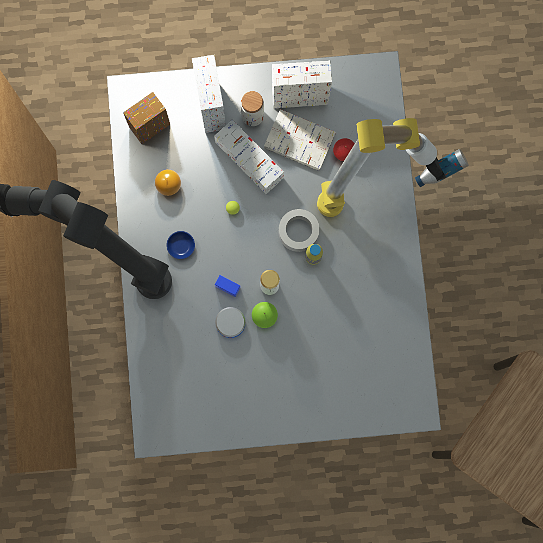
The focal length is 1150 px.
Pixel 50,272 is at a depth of 3.82 m.
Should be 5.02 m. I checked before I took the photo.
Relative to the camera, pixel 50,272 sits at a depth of 5.02 m.
